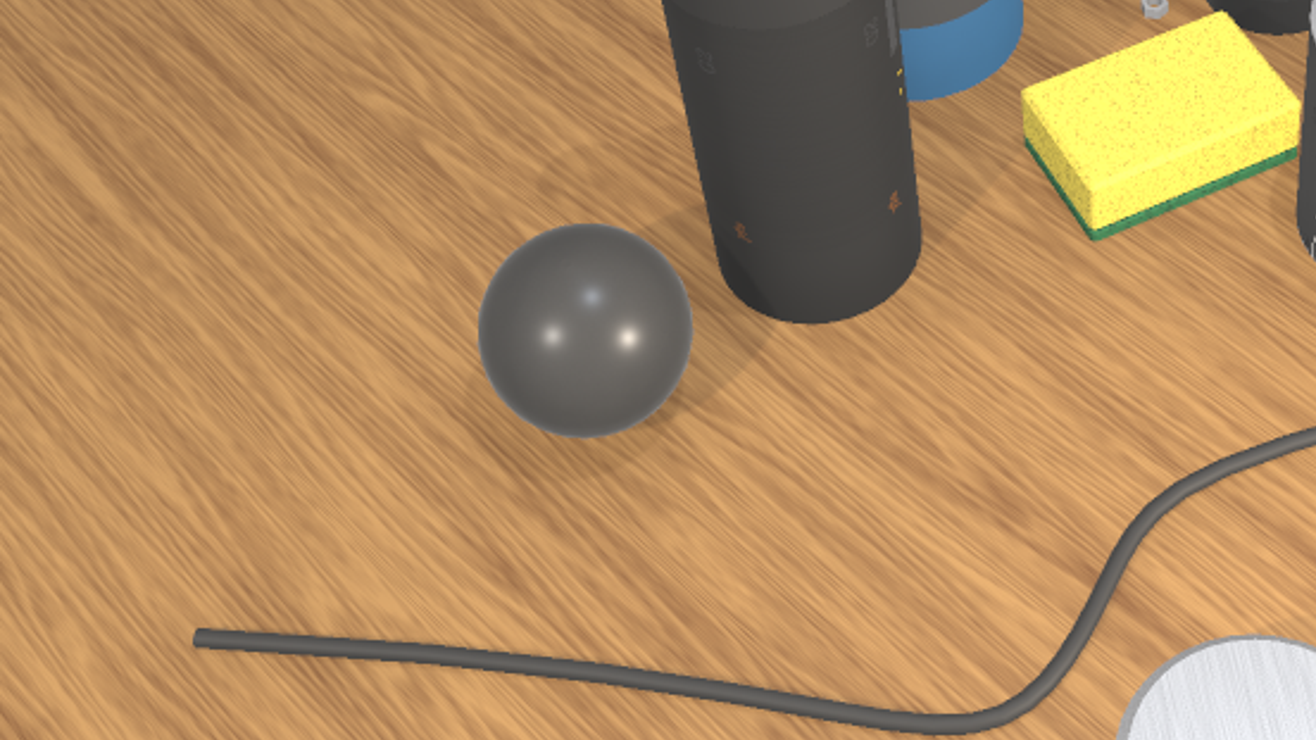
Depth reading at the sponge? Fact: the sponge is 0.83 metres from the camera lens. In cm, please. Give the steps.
Depth: about 83.0 cm (from the question)
No estimate is needed, so the answer is 83.0 cm.
